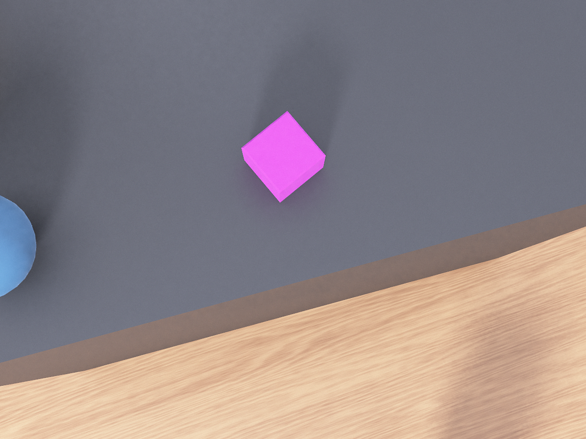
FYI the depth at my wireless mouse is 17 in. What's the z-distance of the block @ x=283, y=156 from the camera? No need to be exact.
11 in.

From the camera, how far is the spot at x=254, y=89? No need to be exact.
12 in.

